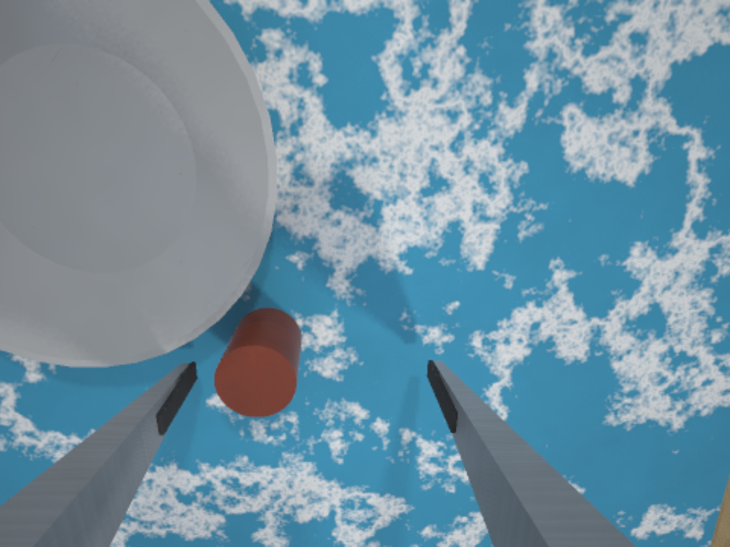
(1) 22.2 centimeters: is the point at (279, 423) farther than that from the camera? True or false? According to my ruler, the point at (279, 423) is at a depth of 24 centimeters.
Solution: true
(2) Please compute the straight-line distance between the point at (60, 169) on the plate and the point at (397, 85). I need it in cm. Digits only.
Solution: 16.8
